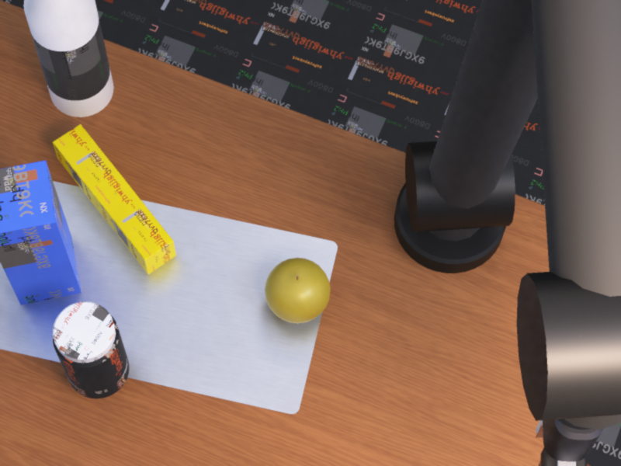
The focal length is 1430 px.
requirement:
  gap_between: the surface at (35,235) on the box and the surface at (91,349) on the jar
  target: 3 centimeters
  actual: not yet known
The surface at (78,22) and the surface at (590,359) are 82 centimeters apart.
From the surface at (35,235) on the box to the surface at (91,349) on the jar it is 13 centimeters.
